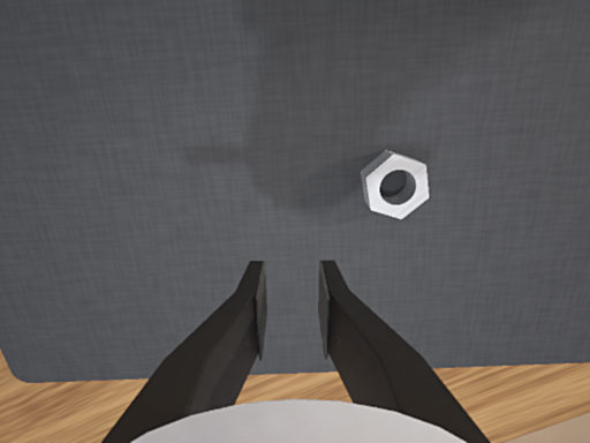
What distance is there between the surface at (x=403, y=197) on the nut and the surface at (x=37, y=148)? approximately 213 millimetres
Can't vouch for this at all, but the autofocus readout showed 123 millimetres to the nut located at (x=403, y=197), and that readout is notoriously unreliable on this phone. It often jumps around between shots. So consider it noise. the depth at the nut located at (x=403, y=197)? approximately 187 millimetres
